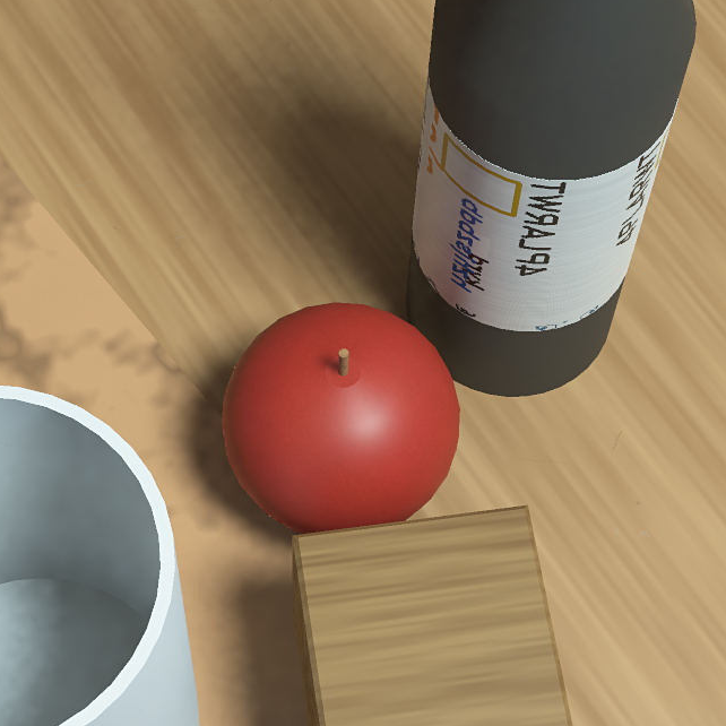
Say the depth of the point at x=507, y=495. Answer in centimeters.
55.5
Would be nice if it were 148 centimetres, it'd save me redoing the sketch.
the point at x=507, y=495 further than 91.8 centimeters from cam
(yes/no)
No
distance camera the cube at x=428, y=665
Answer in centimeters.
47
